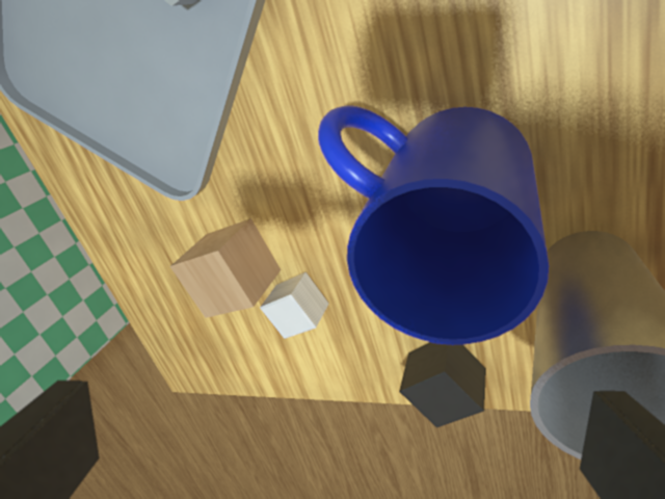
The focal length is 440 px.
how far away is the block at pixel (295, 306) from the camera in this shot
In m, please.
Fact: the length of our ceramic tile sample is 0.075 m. about 0.296 m
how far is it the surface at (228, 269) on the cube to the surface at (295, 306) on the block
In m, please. about 0.052 m
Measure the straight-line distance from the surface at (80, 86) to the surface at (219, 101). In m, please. about 0.105 m
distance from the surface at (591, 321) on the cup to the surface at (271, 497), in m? about 2.165 m
